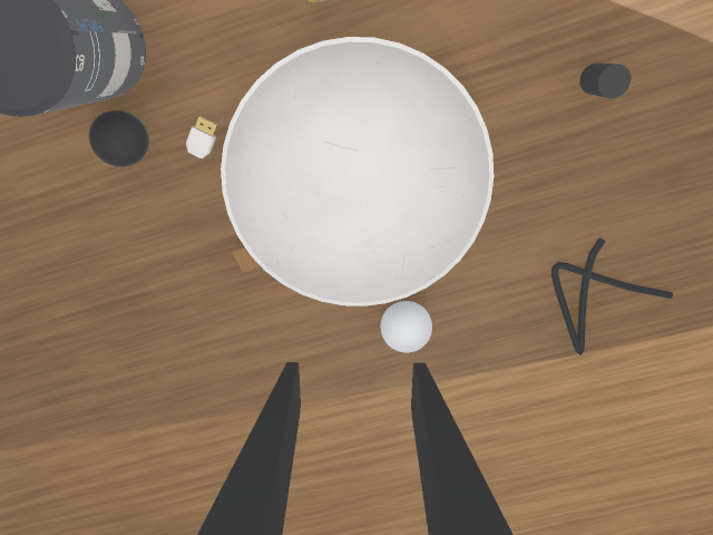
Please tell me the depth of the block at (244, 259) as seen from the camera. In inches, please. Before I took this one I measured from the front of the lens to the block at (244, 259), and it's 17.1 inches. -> 17.1 inches
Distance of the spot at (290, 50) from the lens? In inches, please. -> 15.4 inches
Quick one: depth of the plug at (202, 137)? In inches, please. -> 16 inches
